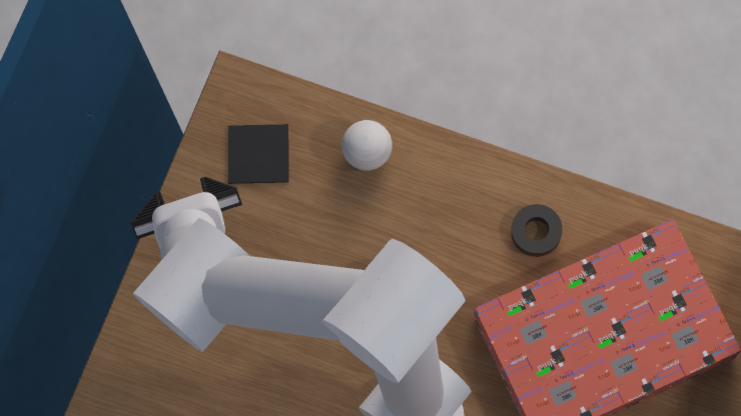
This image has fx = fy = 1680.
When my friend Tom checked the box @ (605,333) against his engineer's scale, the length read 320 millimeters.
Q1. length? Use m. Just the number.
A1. 0.32

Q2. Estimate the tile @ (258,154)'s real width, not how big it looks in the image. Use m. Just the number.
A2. 0.09

